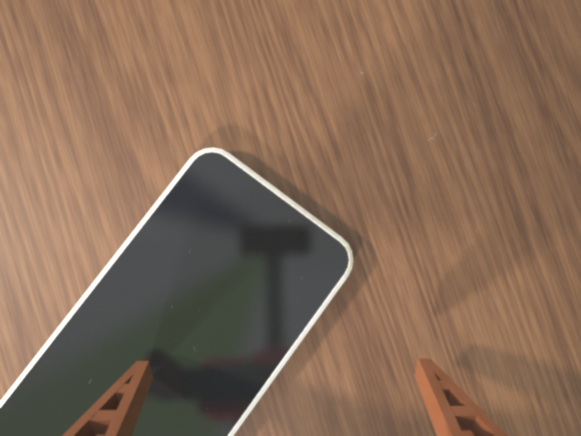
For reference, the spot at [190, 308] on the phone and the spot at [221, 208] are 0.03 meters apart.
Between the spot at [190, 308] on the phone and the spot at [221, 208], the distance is 0.03 meters.
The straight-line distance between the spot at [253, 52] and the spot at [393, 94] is 0.047 meters.
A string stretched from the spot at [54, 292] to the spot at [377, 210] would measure 0.102 meters.
